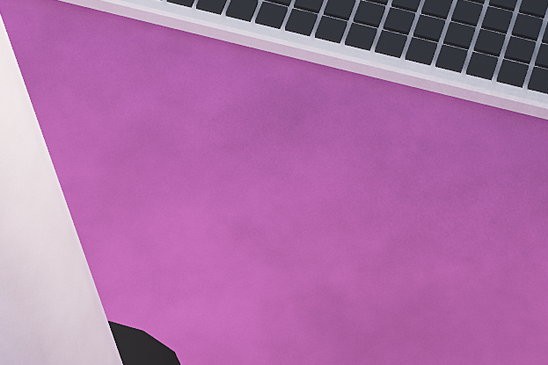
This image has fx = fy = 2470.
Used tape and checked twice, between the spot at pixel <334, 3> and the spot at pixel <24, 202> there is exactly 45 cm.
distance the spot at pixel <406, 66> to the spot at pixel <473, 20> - 4.1 cm
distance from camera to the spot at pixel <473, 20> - 113.9 cm
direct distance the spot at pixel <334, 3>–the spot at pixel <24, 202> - 45 cm
